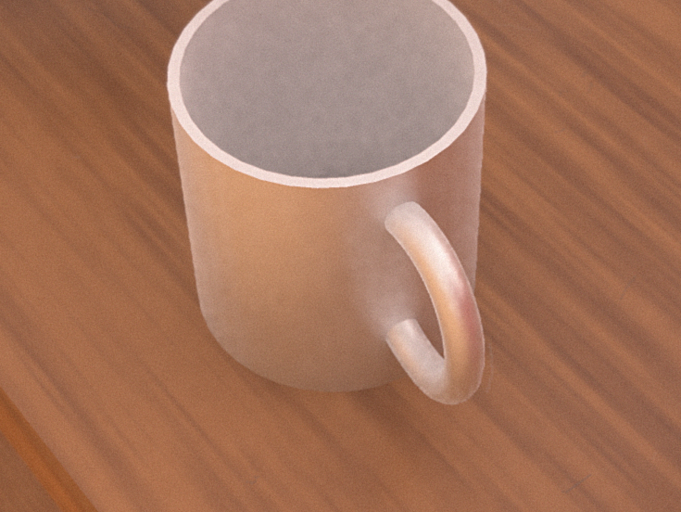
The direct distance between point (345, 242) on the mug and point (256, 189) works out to 2.7 cm.
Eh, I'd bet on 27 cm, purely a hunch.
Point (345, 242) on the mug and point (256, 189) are 2.7 cm apart.
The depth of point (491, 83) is 53.8 cm.
